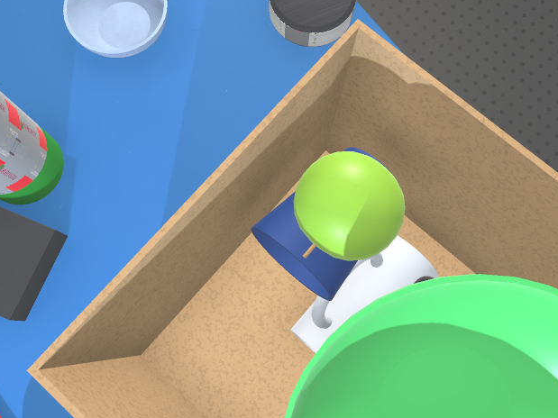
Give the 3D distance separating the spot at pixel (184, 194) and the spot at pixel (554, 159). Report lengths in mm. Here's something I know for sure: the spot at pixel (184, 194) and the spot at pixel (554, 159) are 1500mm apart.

1500mm

